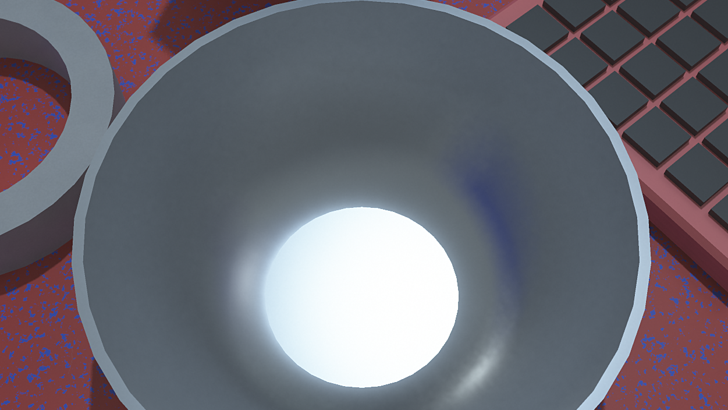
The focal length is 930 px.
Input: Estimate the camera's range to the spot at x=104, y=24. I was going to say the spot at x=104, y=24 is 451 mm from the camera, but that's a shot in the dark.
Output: 353 mm
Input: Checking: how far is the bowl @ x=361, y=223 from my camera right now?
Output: 310 mm
